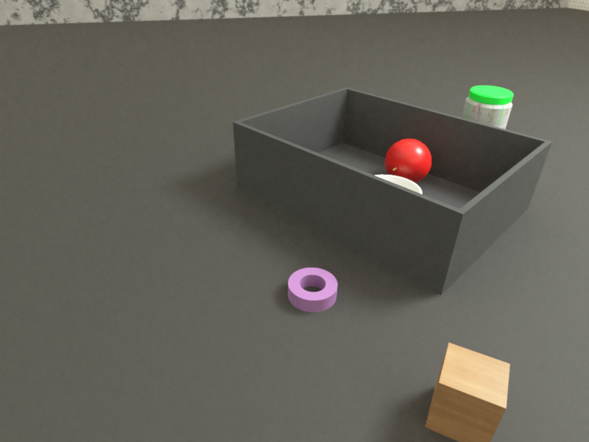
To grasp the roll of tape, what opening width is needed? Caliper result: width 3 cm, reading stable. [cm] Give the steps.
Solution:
Real size = 3.0 cm (your figure)
So the width is 3.0 cm.
